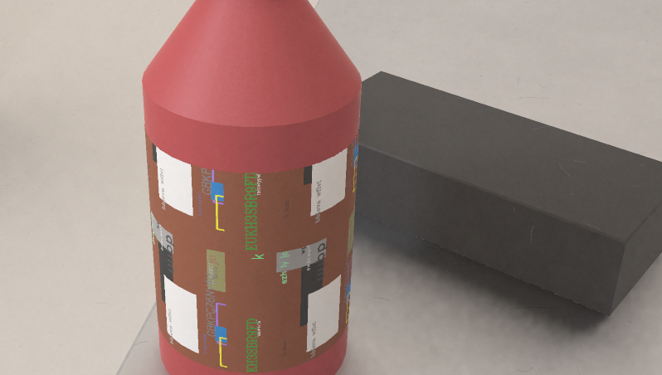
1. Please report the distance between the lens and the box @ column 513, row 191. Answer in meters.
0.401
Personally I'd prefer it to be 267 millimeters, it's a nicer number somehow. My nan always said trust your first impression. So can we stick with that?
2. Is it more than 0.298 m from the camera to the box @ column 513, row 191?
Yes.
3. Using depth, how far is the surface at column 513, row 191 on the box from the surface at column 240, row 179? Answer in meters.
0.146
